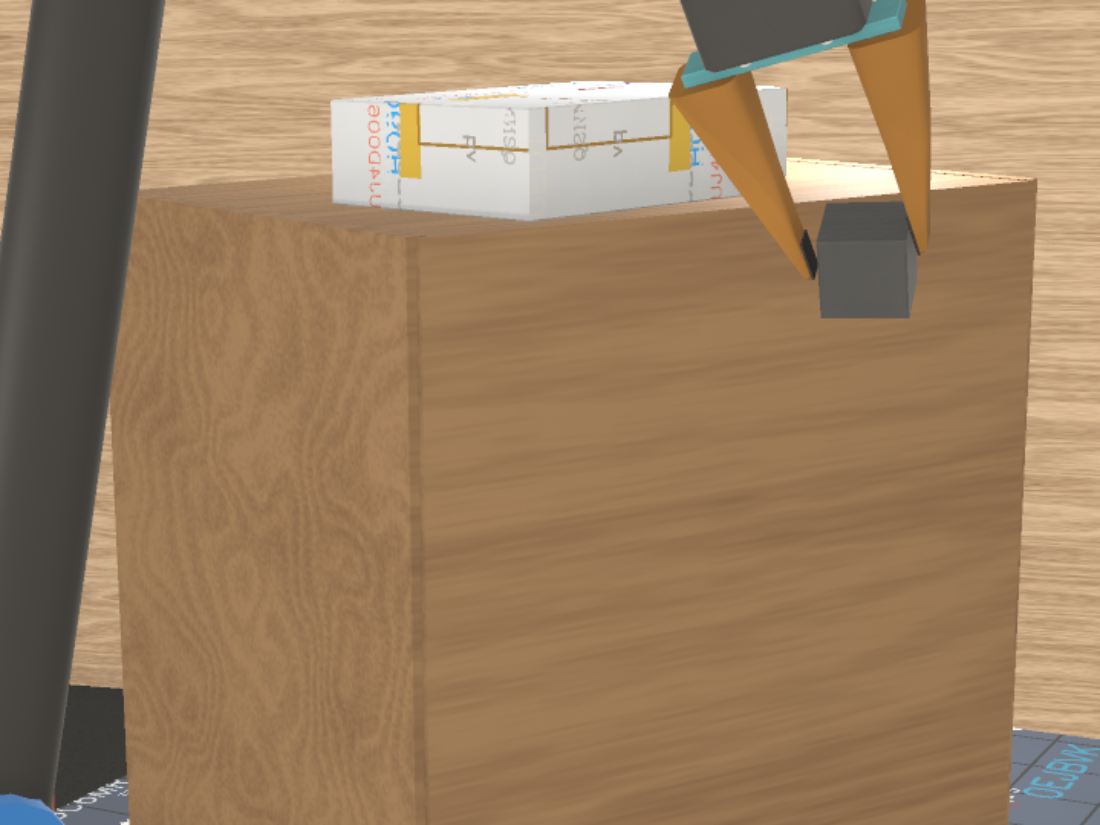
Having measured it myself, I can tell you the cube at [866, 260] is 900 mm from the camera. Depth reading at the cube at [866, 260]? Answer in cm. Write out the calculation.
Distance = 90.0 cm (your figure)
There's nothing to calculate: the depth is 90.0 cm.
